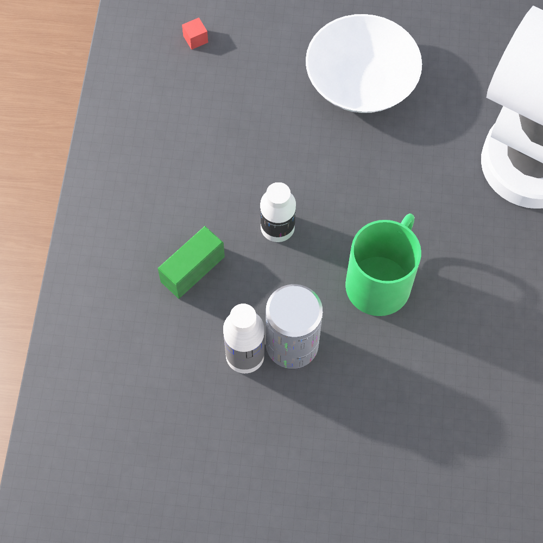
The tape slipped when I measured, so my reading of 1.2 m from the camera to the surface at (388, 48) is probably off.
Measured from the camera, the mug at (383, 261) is 1.43 m away.
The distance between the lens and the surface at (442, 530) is 1.3 m.
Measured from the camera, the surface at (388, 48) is 1.55 m away.
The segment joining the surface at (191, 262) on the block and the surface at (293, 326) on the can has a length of 0.18 m.
